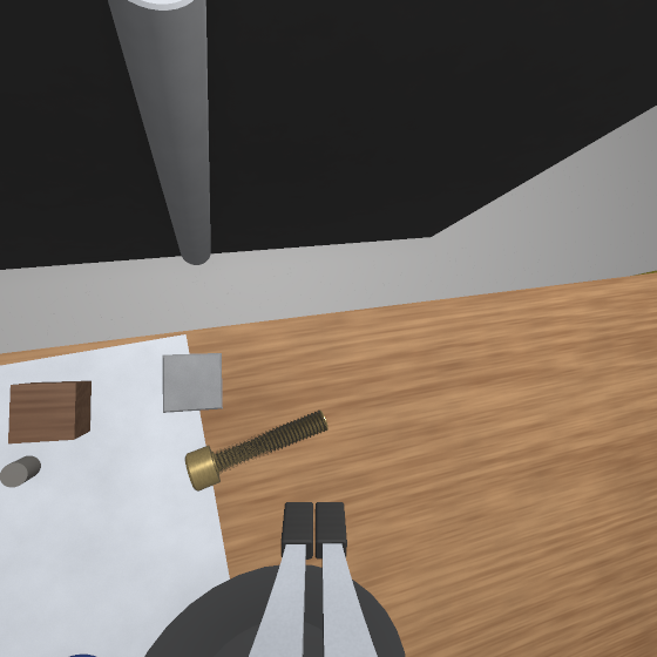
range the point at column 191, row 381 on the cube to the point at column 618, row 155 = 211.7 centimetres
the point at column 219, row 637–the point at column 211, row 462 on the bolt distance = 14.6 centimetres
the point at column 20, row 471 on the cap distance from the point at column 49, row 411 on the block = 5 centimetres
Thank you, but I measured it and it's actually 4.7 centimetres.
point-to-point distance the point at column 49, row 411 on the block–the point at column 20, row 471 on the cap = 4.7 centimetres
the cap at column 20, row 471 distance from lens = 27.6 centimetres
